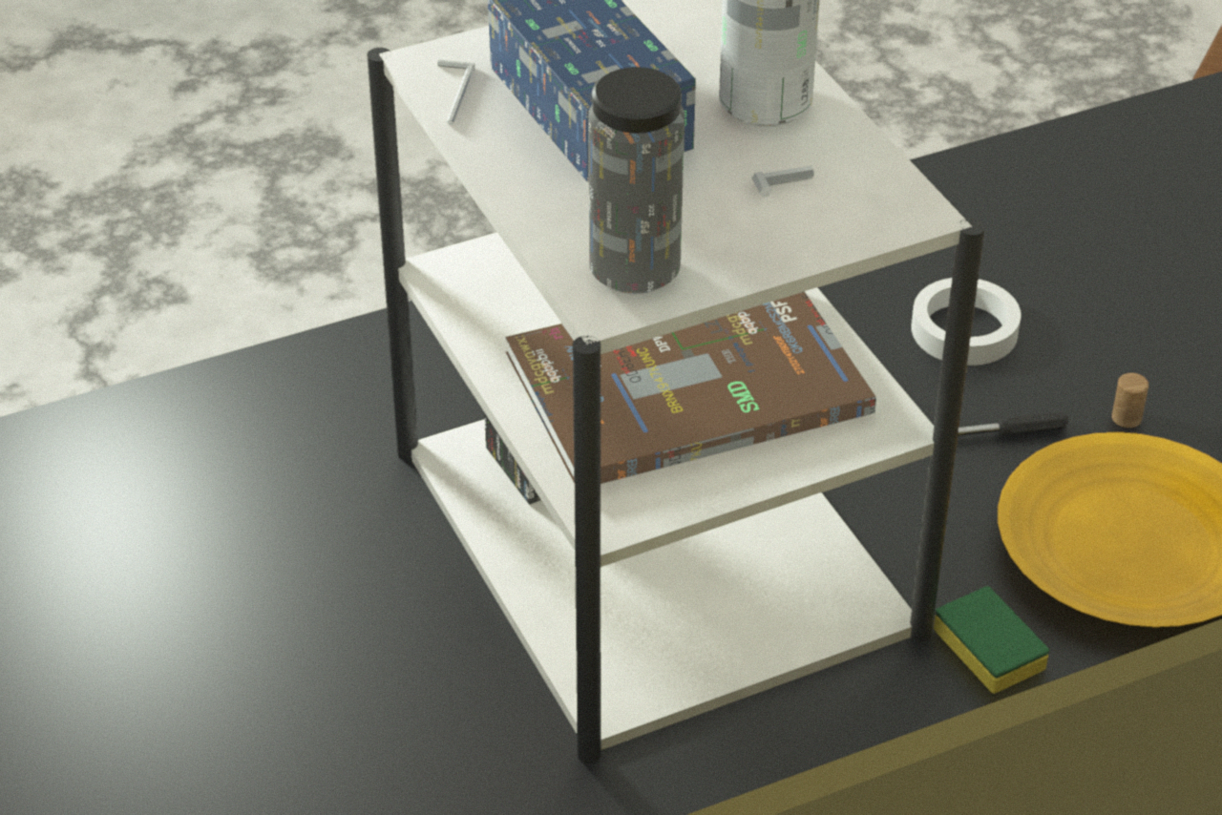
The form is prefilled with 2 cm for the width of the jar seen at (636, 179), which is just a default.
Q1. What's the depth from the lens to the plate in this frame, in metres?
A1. 2.15 m

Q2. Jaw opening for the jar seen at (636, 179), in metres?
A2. 0.06 m

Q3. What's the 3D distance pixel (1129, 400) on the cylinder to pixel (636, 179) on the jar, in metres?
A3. 0.75 m

